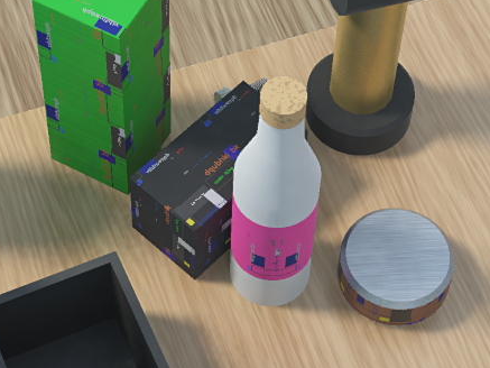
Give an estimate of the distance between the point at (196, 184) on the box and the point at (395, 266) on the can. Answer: 15.8 centimetres
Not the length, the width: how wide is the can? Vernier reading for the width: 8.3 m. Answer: Roughly 8.3 centimetres. The 8.3 m figure must have the wrong number or unit.
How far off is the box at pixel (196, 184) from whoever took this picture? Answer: 119.4 centimetres
